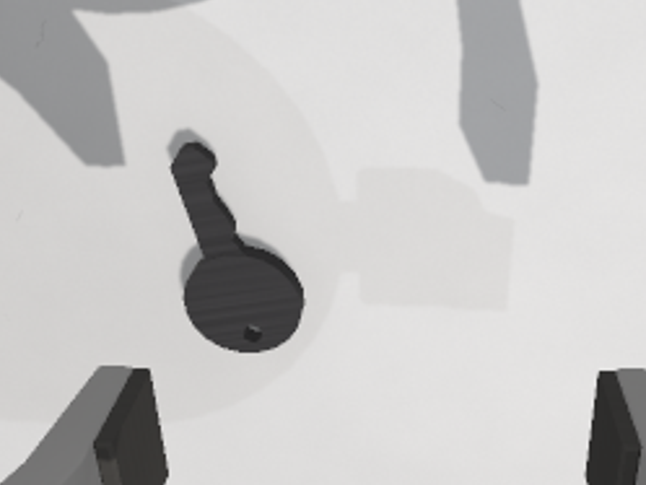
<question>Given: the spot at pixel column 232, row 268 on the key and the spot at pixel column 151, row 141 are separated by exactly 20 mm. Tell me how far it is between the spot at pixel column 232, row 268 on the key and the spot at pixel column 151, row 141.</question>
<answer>That's given as 20 mm.</answer>
